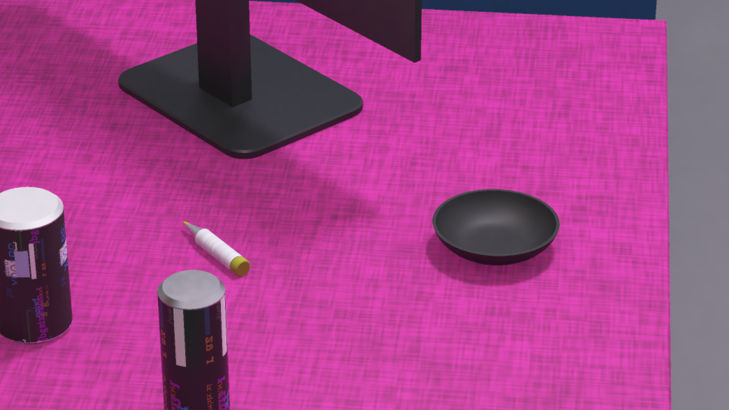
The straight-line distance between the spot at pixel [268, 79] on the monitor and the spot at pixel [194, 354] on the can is 0.6 m.
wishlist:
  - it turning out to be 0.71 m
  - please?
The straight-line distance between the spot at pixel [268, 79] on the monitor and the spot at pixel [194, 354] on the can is 0.6 m.
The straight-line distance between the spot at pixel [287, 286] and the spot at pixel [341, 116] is 0.3 m.
